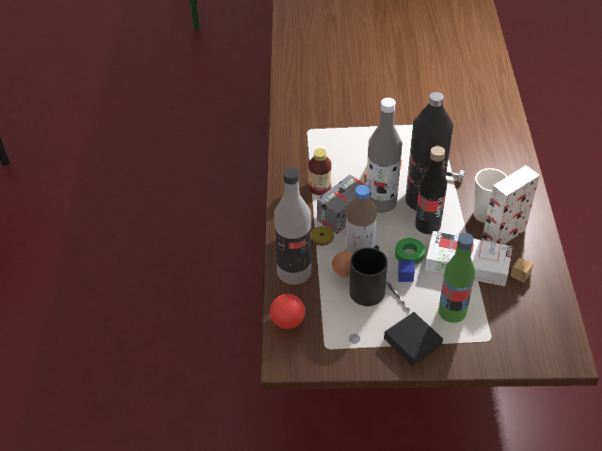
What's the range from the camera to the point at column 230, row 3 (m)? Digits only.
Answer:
3.8
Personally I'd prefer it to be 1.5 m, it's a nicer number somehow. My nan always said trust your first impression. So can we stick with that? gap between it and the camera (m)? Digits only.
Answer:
3.8
